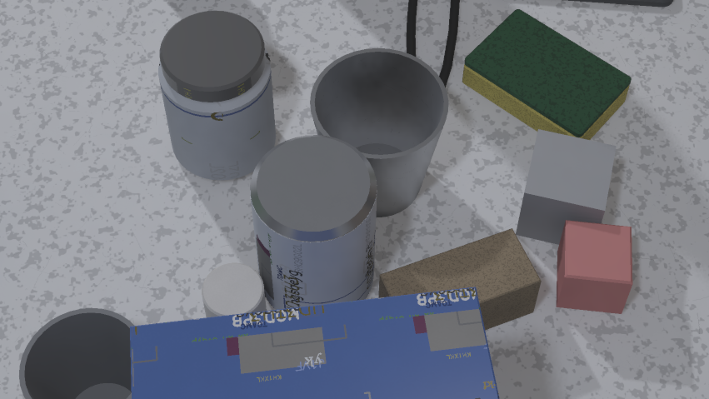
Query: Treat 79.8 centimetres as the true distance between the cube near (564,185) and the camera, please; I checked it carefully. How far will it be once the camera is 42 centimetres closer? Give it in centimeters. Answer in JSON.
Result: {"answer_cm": 37.8}
